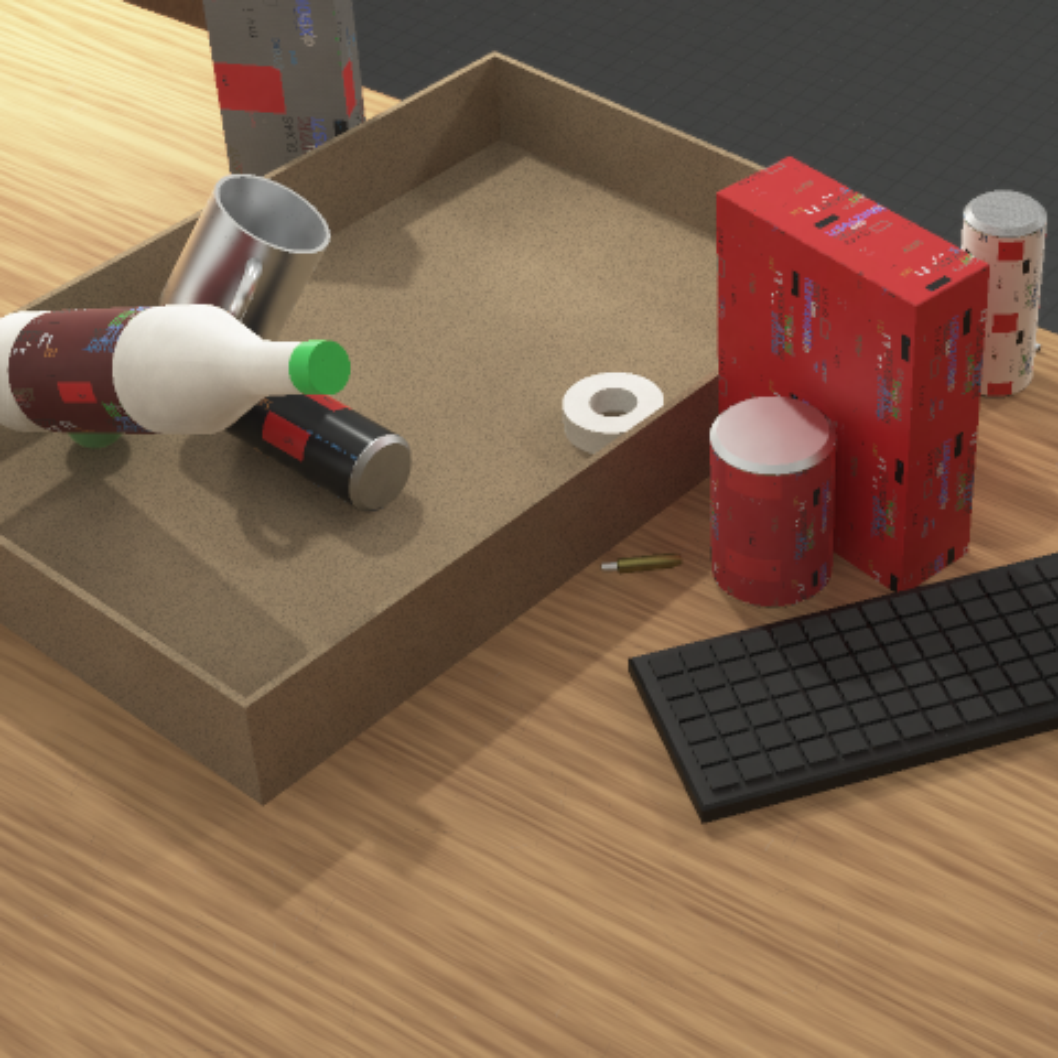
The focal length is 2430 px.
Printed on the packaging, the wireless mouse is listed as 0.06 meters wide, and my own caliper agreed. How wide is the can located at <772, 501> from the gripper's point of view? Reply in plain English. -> I'd say 0.07 meters.
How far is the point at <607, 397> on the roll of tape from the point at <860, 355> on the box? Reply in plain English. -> Approximately 0.26 meters.
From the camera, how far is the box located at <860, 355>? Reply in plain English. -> 1.39 meters.
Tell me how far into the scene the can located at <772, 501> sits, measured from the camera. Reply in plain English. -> About 1.41 meters.
